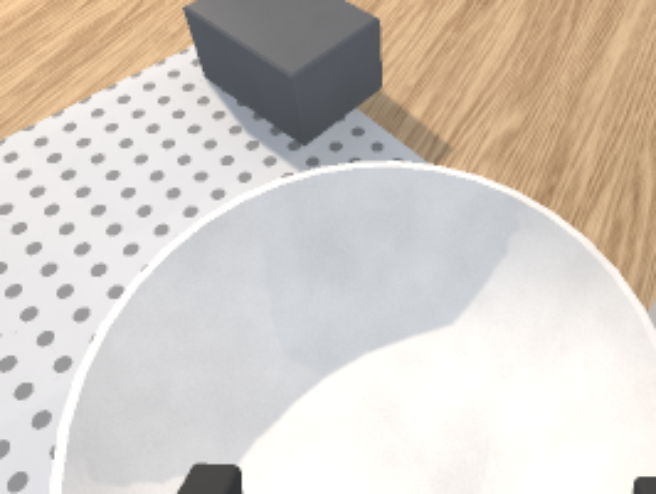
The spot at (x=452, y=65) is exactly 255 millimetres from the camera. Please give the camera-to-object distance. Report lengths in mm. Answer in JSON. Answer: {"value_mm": 255}
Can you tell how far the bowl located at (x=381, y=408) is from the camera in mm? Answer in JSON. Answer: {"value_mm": 176}
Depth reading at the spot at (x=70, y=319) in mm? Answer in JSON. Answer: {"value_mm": 205}
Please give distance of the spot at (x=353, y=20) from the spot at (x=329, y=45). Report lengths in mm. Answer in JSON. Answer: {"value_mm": 16}
